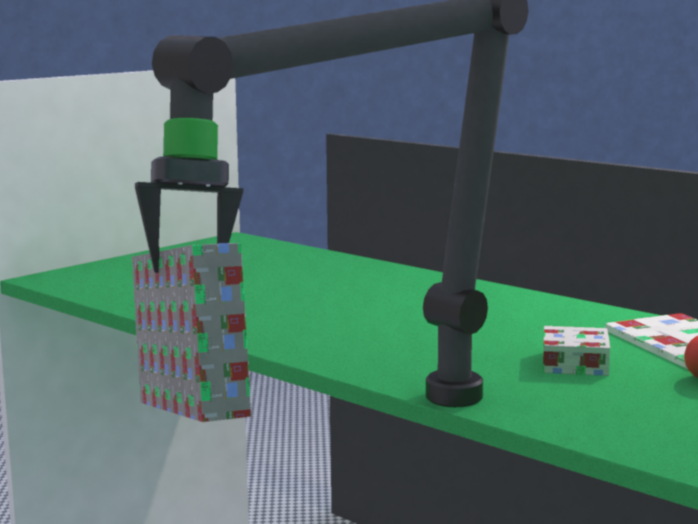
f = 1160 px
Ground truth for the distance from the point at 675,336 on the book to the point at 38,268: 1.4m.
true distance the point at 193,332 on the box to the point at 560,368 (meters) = 0.8
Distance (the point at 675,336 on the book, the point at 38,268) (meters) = 1.4
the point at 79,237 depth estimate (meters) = 2.7
